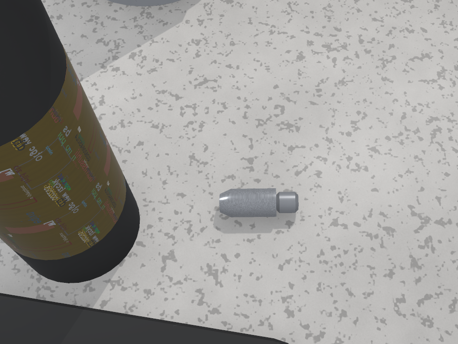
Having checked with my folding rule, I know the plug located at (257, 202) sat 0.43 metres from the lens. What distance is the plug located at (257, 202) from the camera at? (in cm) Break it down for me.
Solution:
Depth = 43.0 cm (as stated)
No estimate is needed, so the answer is 43.0 cm.
